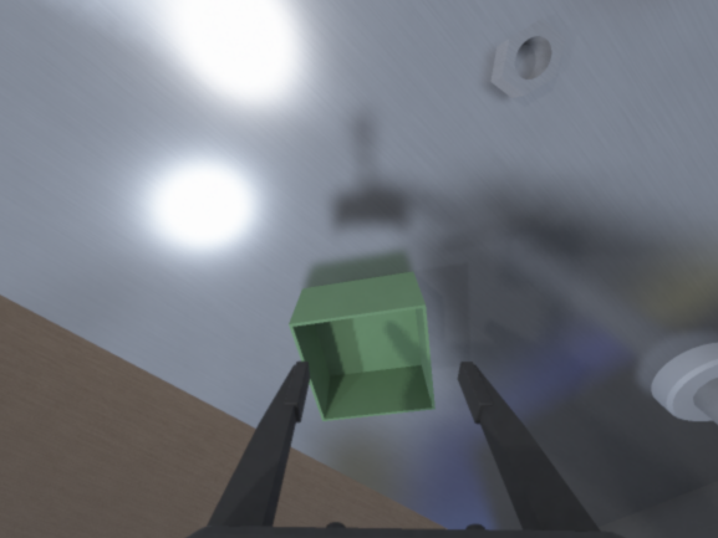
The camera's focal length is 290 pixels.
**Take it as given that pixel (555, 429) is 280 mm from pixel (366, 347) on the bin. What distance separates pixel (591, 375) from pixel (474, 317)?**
167 mm

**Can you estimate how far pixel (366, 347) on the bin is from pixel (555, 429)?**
280 mm

